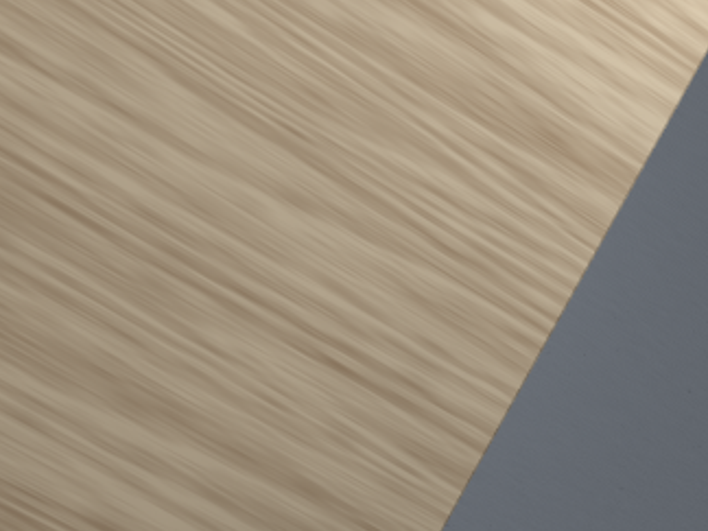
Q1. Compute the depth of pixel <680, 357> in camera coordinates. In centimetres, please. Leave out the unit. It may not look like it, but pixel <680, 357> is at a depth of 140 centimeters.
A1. 140

